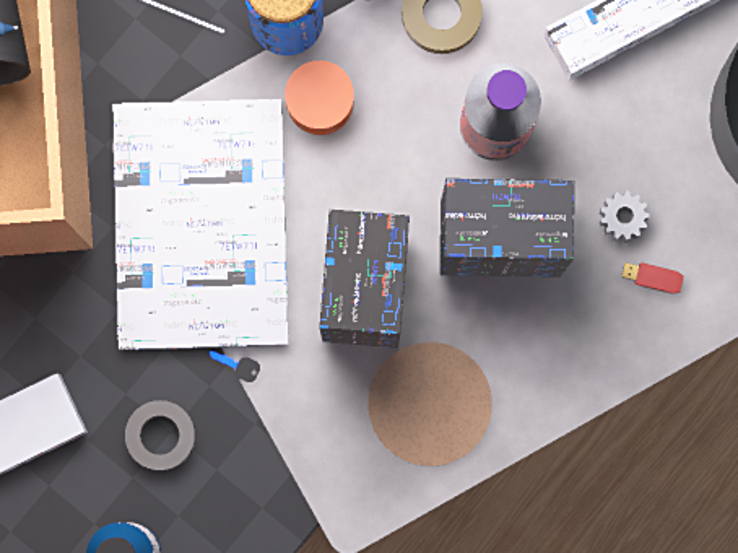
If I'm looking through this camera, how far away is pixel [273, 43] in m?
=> about 2.2 m
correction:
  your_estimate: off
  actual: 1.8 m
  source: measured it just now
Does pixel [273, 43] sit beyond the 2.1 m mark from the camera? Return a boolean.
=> false
